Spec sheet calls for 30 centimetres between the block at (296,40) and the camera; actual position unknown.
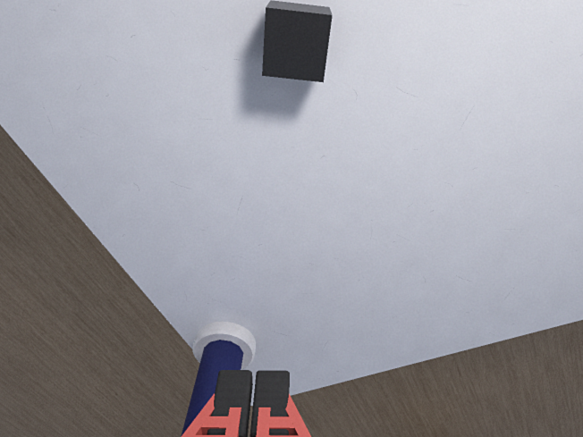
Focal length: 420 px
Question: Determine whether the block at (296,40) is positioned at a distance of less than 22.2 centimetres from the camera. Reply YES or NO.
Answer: NO

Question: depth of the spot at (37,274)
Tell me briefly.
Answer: Estimated at 141.9 centimetres.

